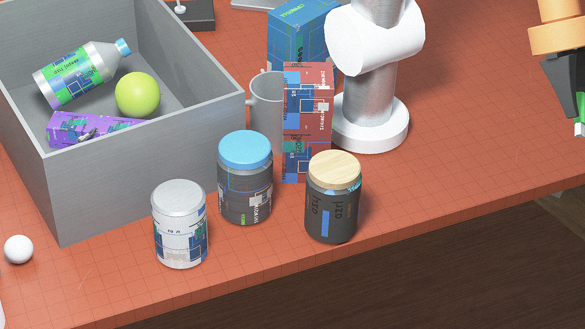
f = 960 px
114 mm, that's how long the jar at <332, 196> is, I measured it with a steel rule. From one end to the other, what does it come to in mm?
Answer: 114 mm
